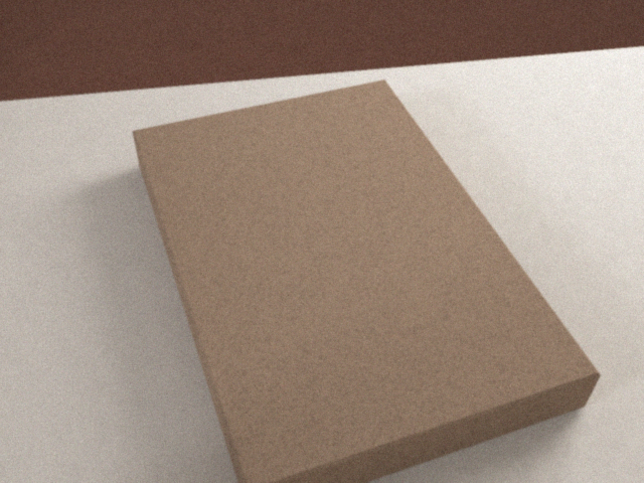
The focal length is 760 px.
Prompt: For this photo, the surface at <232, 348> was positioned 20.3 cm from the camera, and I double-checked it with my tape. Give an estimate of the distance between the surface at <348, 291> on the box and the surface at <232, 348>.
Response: 3.8 cm

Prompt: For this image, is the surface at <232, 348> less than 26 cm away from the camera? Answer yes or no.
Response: yes

